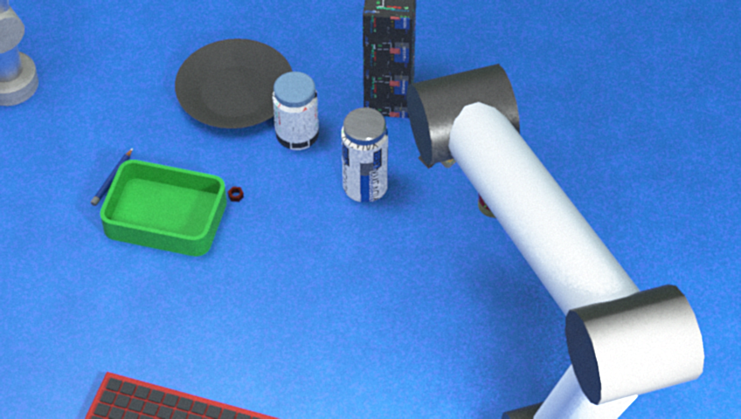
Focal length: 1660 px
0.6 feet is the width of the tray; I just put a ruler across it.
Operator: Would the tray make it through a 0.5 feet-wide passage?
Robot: Nope
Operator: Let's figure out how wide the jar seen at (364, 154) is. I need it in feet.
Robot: Width-wise, the jar seen at (364, 154) comes in at 0.2 feet.
